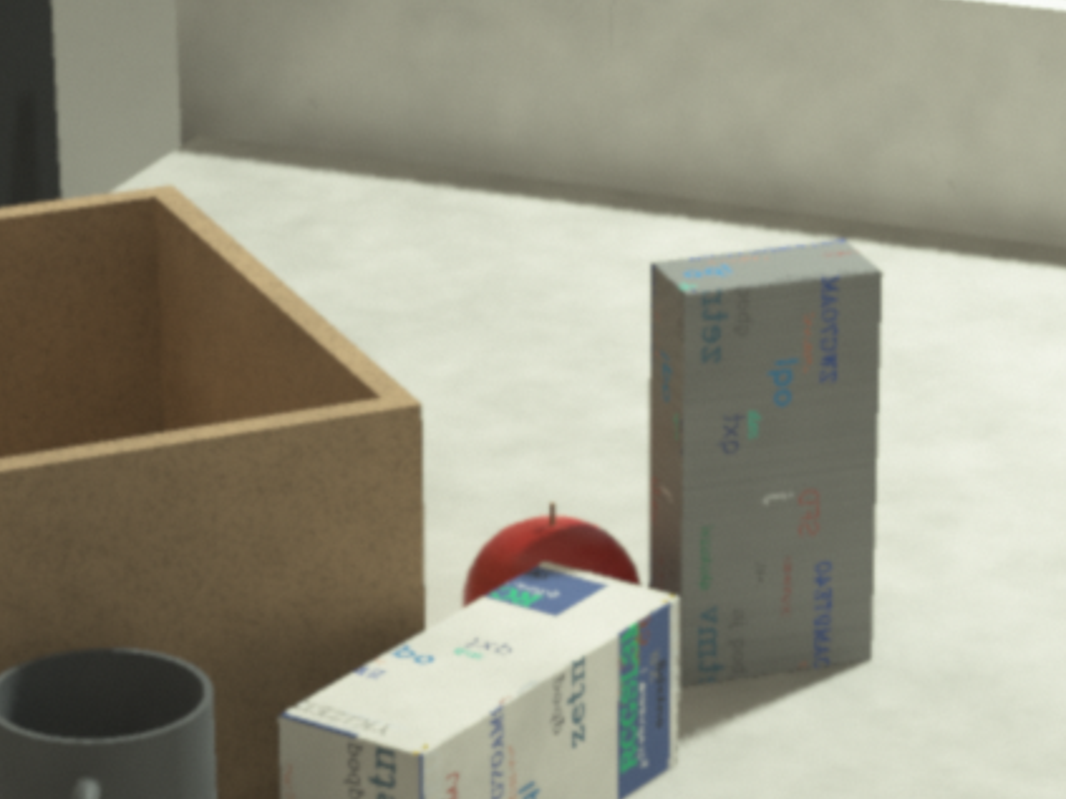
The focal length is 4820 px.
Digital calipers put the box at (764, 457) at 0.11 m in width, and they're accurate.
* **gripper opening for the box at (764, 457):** 0.11 m
